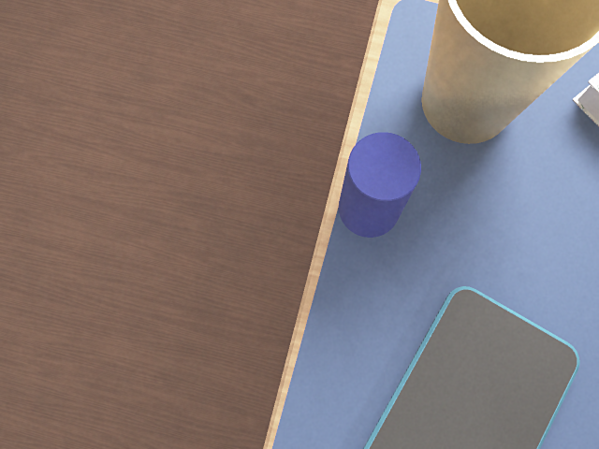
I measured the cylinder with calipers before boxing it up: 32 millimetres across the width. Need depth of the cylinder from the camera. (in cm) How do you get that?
Actual span ≈ 3.2 cm, as given
Endpoints: (346, 169), (408, 200)
Span in pixels = √((408 − 346)² + (200 − 169)²) = 69 px
Focal length ≈ 710 px
Distance = focal length × actual span ÷ span in pixels = 710 × 3.2 ÷ 69 = 32.9 cm
